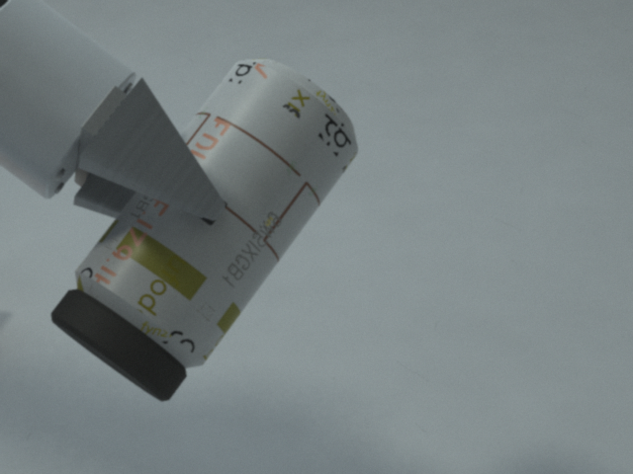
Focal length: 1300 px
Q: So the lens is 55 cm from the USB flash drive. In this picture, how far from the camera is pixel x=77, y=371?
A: 73.8 cm
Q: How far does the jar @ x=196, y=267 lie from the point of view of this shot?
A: 47.2 cm
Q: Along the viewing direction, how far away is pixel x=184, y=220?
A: 47.4 cm
